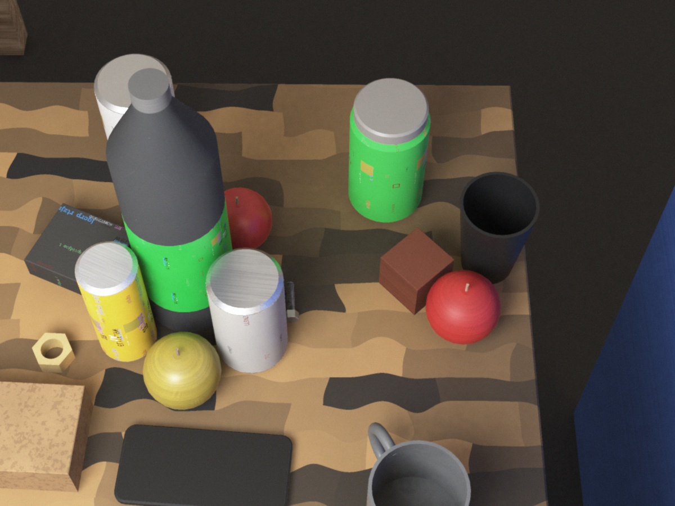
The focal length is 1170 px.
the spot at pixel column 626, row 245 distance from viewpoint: 87 in
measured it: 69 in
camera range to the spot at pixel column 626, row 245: 69 in
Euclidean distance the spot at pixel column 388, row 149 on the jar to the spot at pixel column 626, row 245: 39 in
